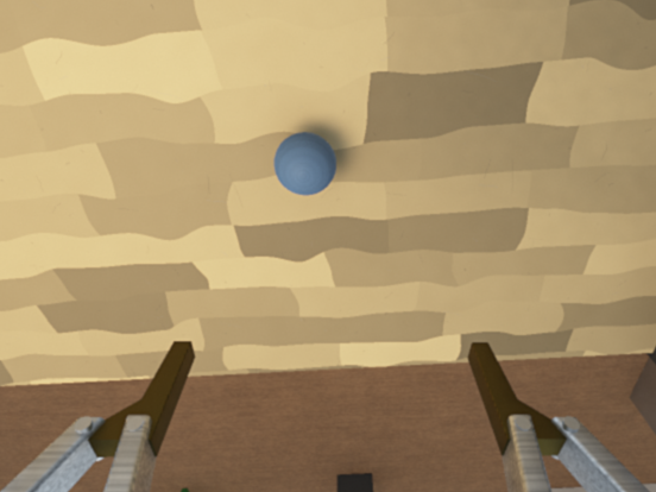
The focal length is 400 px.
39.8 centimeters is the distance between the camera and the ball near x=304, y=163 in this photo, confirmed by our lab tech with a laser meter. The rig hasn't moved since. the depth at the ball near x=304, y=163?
39.8 centimeters
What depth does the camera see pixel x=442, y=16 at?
about 38 centimeters
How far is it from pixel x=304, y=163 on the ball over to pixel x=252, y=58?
about 12 centimeters
